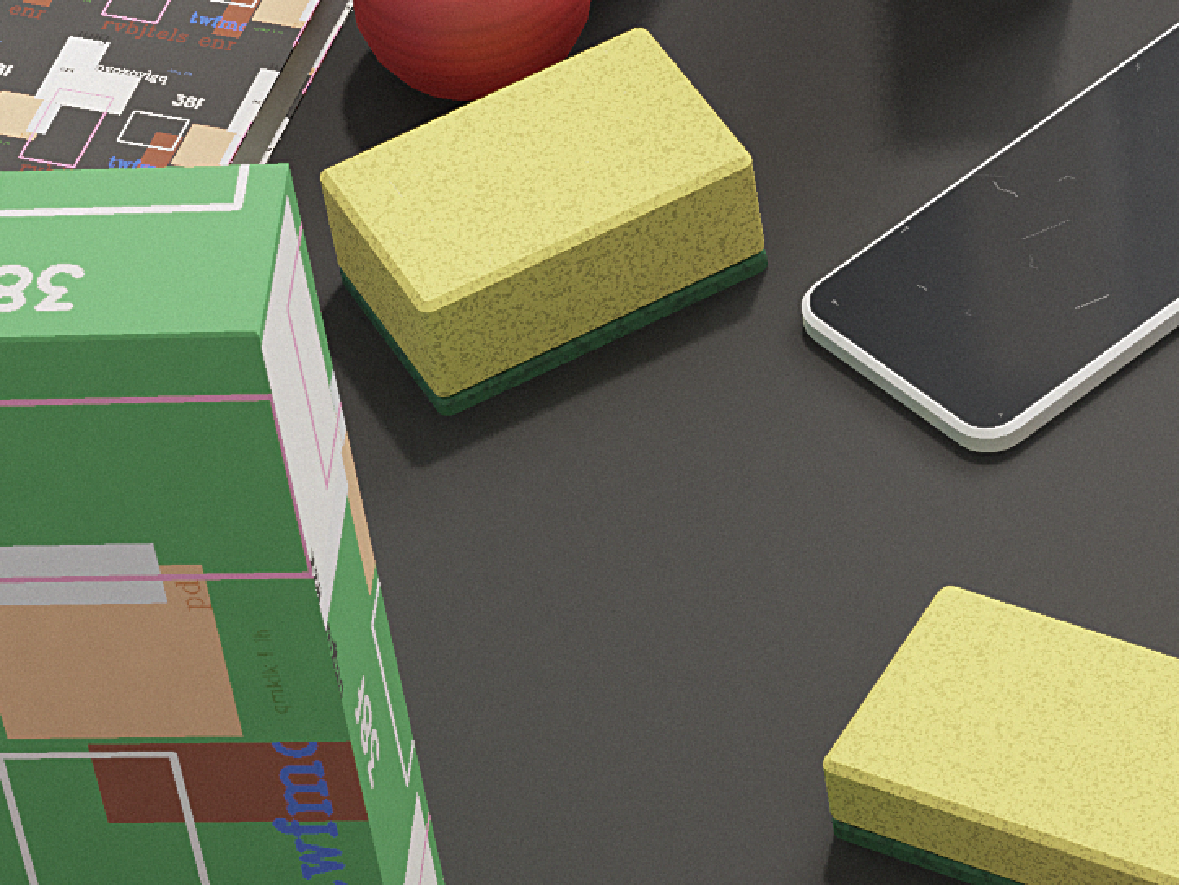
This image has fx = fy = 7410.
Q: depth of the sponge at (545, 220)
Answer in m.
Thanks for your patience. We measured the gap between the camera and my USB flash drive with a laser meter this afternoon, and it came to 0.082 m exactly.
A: 1.86 m
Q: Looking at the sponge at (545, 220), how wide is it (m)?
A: 0.07 m
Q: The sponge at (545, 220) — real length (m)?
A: 0.1 m
